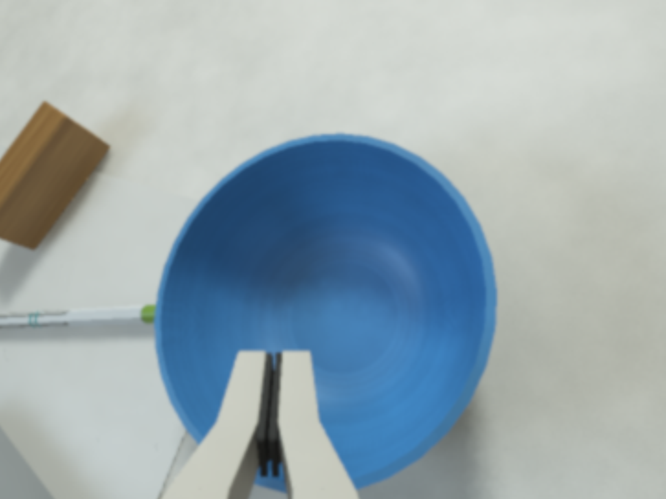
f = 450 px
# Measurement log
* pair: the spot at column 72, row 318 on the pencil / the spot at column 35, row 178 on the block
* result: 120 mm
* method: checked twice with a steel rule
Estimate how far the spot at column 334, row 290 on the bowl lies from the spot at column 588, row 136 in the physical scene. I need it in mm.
169 mm
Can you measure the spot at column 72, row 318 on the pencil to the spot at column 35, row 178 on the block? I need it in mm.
120 mm
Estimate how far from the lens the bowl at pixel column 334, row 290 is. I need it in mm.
277 mm
